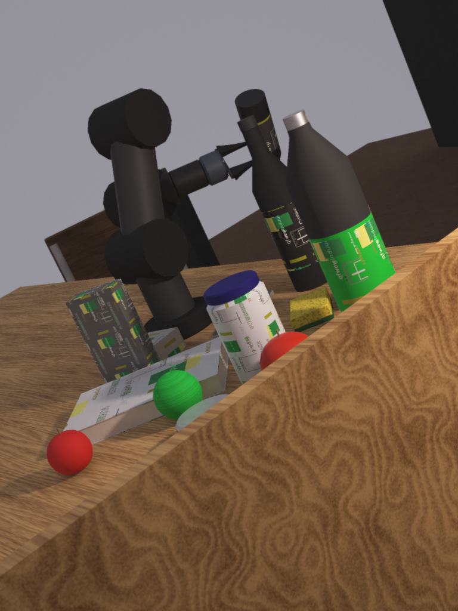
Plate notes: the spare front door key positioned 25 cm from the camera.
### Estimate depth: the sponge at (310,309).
About 141.8 cm.

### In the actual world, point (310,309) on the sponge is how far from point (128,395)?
About 29.8 cm.

